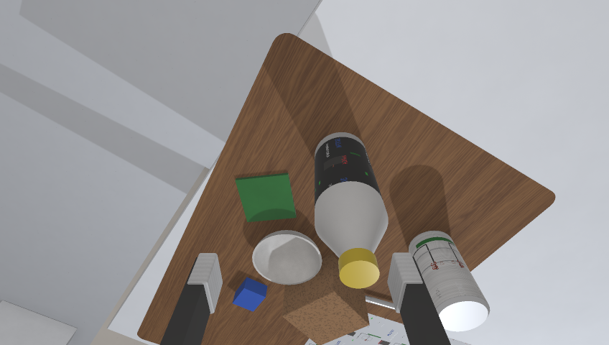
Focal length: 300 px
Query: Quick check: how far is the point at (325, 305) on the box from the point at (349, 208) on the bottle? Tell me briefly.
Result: Estimated: 24.4 cm.
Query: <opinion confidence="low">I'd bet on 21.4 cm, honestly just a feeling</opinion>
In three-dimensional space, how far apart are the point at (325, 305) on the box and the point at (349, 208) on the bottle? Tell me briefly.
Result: Just about 24.4 cm.
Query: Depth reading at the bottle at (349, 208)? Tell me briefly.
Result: Roughly 25.7 cm from the viewpoint.
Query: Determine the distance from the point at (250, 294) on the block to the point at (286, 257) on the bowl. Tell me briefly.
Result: They're about 9.2 cm apart.
